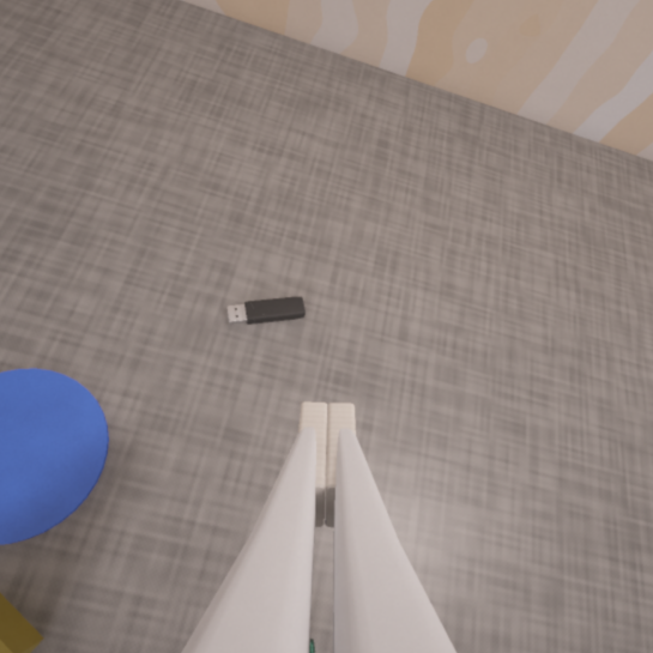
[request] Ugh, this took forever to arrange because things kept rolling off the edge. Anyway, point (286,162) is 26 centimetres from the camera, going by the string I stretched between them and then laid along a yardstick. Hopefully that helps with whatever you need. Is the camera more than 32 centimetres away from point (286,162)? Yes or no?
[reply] No.
